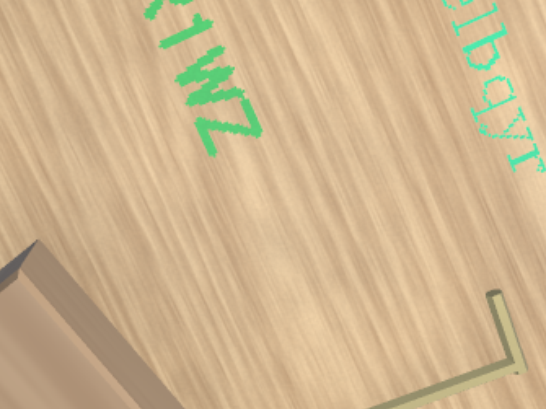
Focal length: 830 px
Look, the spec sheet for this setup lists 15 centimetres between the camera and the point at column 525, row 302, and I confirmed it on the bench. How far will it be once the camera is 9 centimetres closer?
6 centimetres.
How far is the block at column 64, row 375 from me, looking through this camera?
12.2 centimetres.
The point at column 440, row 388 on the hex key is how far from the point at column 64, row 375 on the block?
6.5 centimetres.
